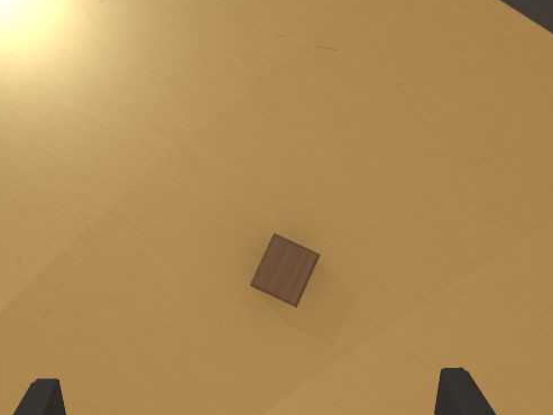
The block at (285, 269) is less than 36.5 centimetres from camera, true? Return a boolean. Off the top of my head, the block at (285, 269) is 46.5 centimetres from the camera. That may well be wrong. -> true
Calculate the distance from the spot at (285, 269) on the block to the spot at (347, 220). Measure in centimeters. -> roughly 4.5 centimetres
